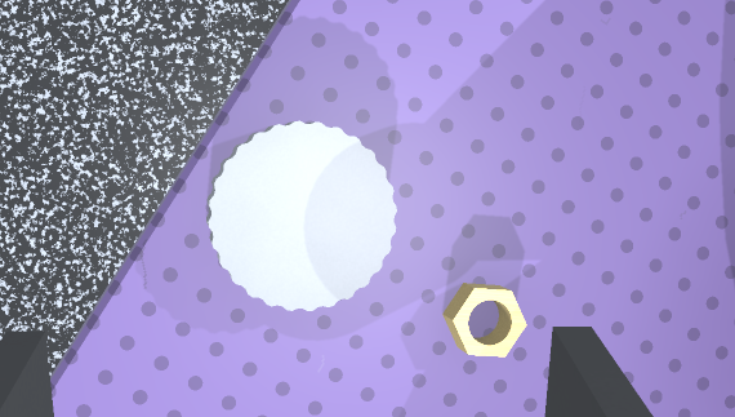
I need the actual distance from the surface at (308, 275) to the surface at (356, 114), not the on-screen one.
roughly 0.049 metres

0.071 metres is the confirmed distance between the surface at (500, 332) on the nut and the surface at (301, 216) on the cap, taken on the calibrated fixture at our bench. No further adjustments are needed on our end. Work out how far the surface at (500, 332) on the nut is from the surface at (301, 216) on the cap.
0.071 metres

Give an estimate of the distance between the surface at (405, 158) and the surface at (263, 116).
roughly 0.043 metres

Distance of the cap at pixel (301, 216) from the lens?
roughly 0.243 metres

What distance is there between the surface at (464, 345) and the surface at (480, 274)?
roughly 0.023 metres

